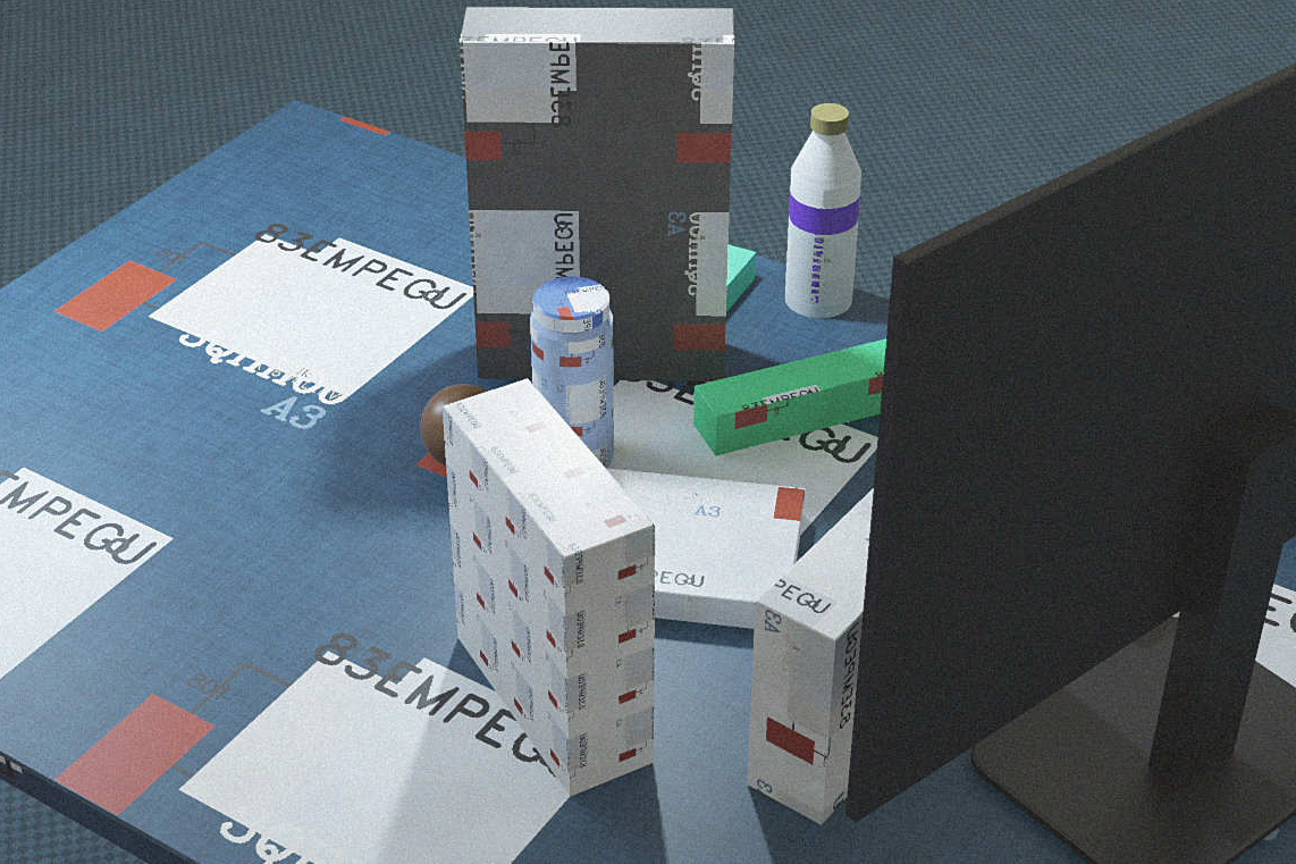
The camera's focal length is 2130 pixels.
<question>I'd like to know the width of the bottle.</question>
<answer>0.06 m</answer>
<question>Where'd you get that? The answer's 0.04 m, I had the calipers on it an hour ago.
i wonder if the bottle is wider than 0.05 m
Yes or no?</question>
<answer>no</answer>
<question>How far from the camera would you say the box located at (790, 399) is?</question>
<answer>1.18 m</answer>
